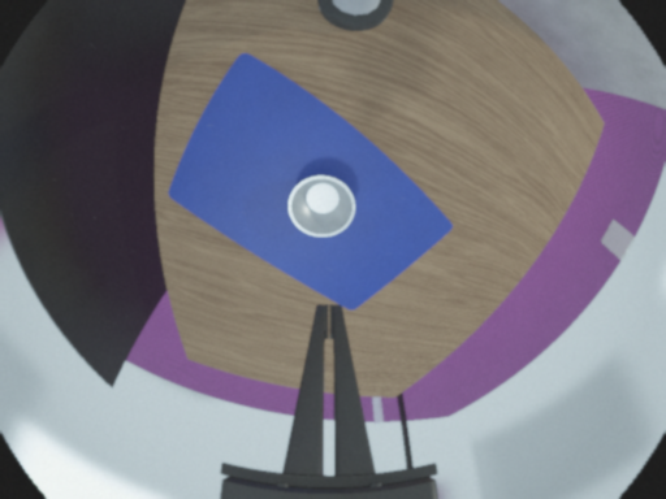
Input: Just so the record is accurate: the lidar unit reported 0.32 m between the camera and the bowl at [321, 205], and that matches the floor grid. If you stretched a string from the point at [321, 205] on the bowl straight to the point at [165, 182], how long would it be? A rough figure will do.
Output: approximately 0.25 m
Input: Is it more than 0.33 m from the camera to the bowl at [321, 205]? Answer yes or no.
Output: no
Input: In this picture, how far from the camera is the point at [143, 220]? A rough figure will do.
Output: approximately 0.54 m
